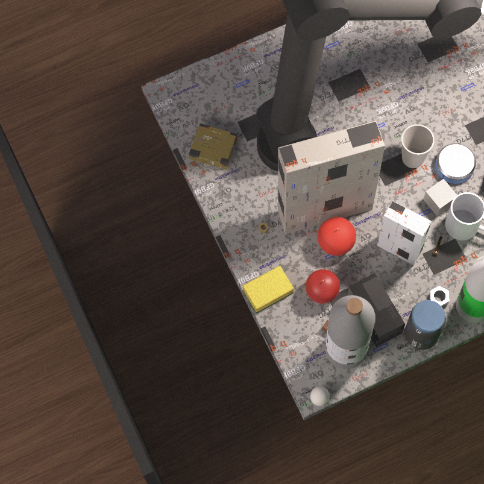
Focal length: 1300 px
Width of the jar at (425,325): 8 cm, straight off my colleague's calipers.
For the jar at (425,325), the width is 8 cm.
